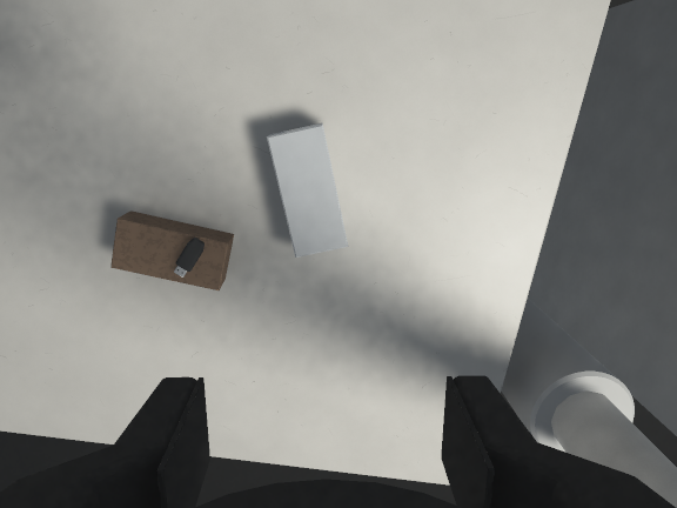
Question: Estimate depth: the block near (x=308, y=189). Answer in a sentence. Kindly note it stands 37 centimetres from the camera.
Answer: That's given as 37 centimetres.

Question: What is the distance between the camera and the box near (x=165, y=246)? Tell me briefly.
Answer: Depth: 37.8 centimetres.

